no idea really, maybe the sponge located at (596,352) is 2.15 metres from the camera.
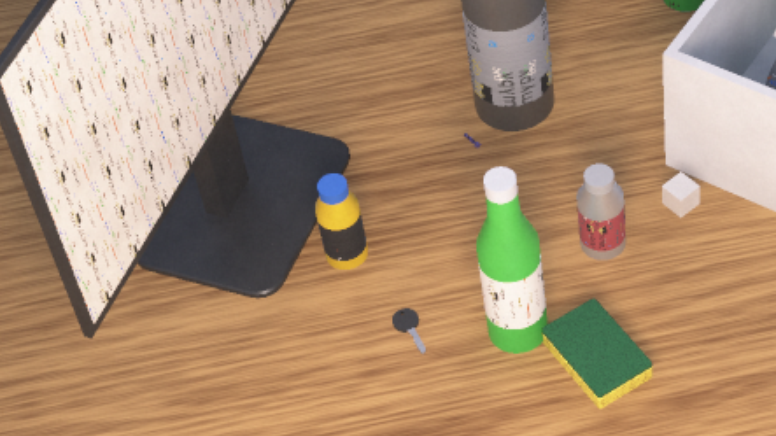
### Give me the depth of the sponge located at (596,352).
1.93 metres

